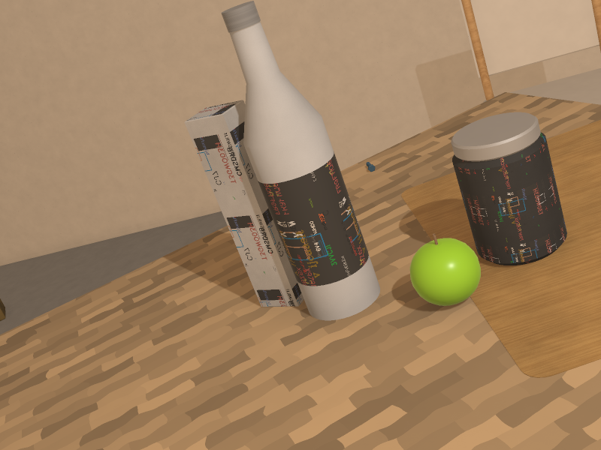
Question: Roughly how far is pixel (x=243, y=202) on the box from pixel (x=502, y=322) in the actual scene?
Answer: The Euclidean distance from pixel (x=243, y=202) on the box to pixel (x=502, y=322) measures 26.9 cm.

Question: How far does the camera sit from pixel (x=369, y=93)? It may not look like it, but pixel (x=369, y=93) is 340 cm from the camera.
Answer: Pixel (x=369, y=93) has a depth from the camera of 340 cm.

